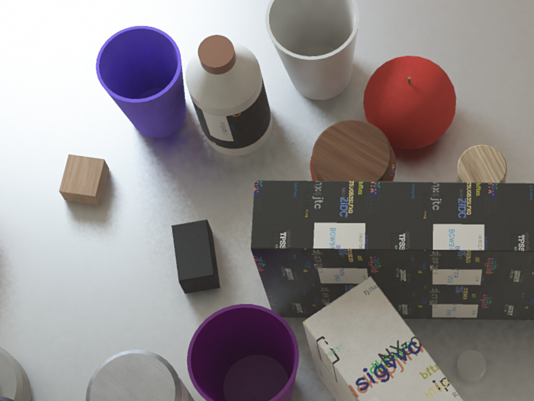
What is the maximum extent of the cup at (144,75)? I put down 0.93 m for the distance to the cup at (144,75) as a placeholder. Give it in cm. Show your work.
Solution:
Distance ≈ 125.6 cm
Opposite edges: (114, 34), (184, 120)
Size in pixels = √((184 − 114)² + (120 − 34)²) = 111 px
Focal length ≈ 1430 px
Actual size = distance × size in pixels ÷ focal length = 125.6 × 111 ÷ 1430 = 9.7 cm
